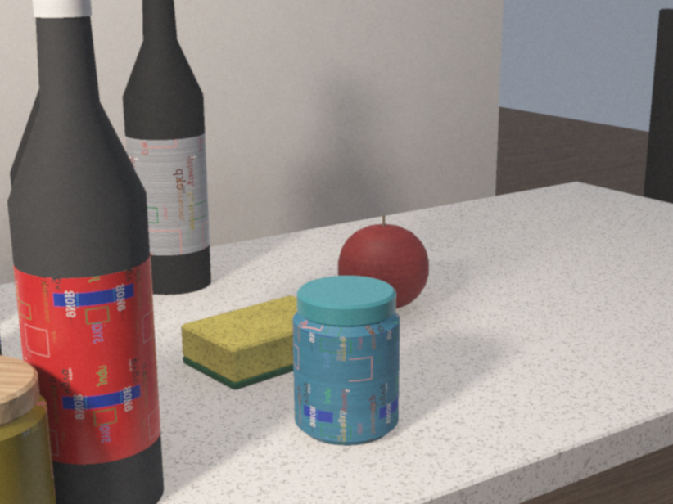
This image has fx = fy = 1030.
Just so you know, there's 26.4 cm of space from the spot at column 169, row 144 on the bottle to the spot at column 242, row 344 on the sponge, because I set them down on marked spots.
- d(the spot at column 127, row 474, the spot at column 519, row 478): 25.7 cm
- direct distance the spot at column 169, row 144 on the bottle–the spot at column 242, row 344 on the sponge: 26.4 cm
